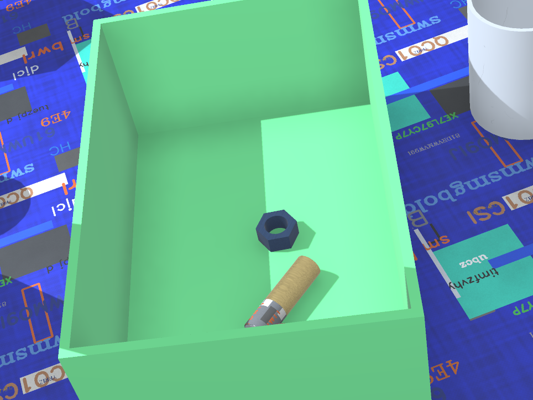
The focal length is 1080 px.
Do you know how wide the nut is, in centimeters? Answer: 2.9
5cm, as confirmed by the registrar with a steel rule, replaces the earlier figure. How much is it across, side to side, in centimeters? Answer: 5
